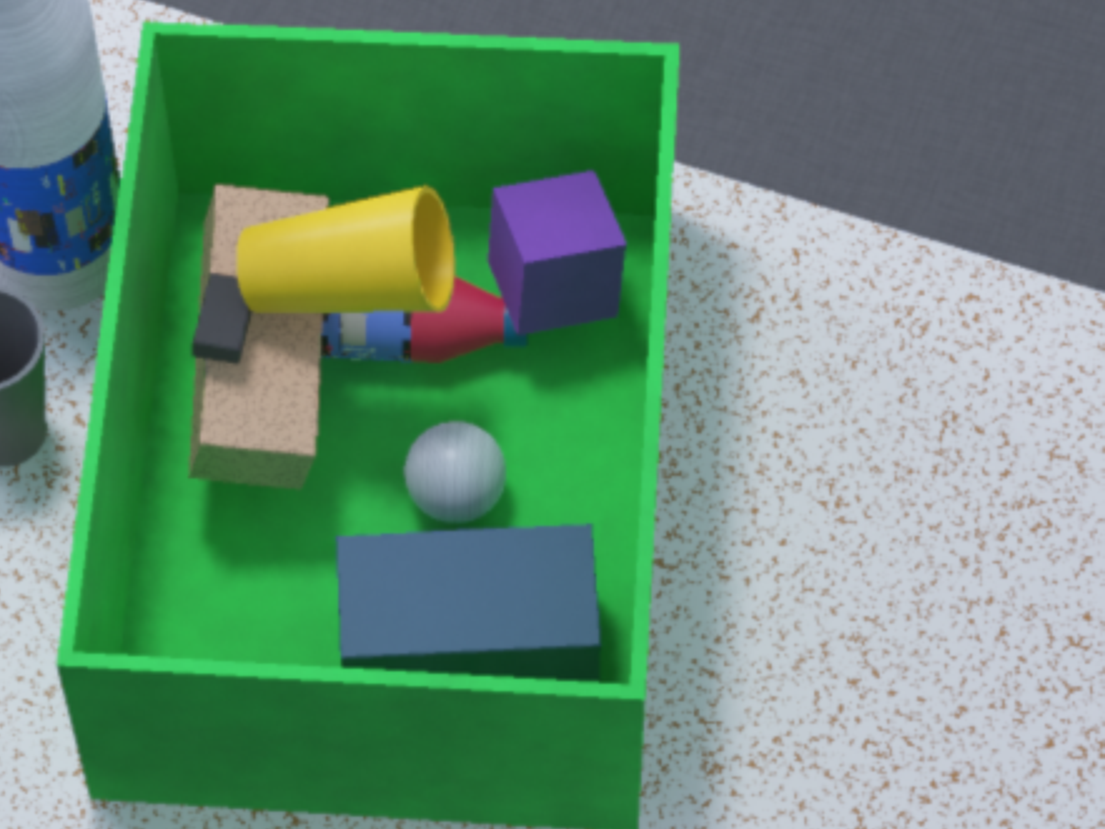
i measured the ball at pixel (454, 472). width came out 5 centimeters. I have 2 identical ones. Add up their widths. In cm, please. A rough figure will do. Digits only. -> 10
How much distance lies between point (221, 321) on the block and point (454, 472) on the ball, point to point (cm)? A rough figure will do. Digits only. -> 14
